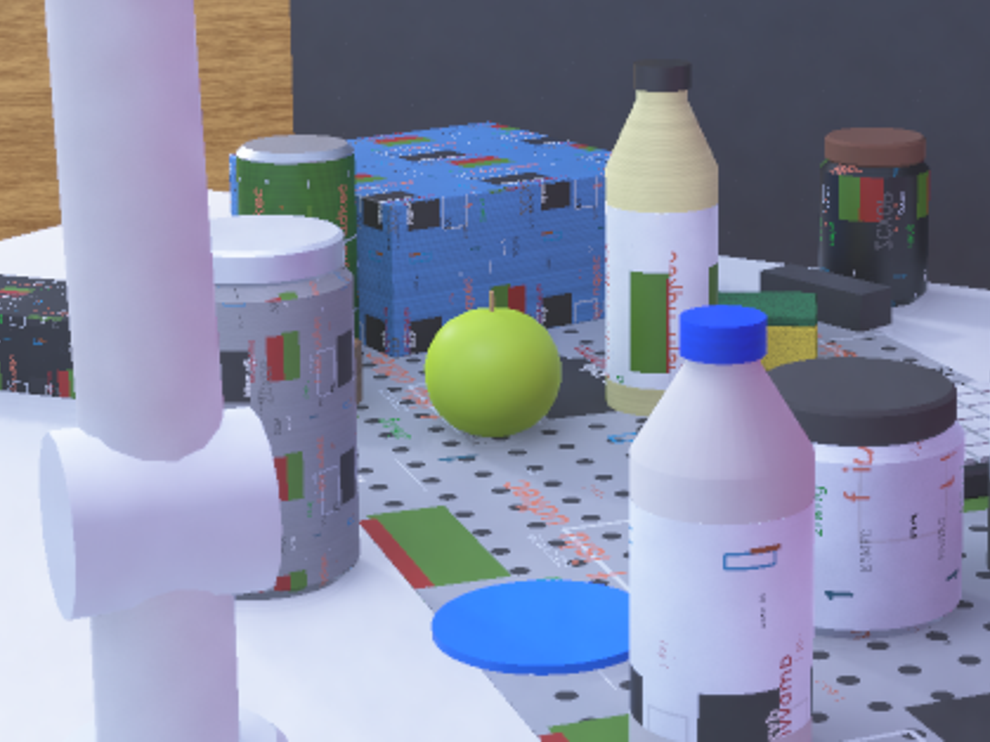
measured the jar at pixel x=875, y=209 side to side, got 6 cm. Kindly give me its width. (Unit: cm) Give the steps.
Real size ≈ 6.0 cm (given)
Answer: 6.0 cm
